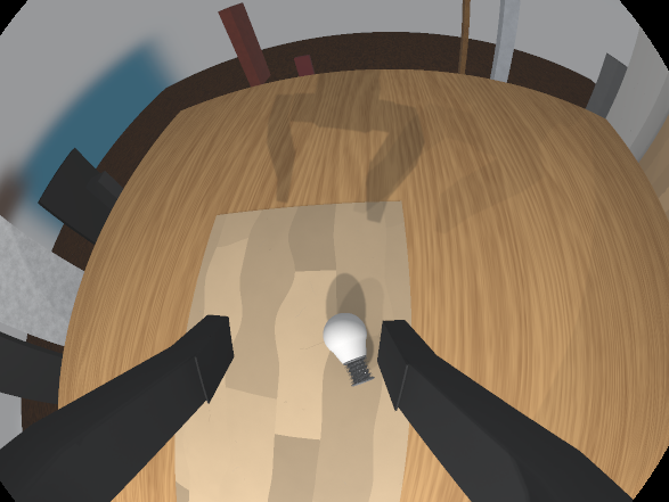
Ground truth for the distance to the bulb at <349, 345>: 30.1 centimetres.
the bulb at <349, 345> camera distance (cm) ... 30.1
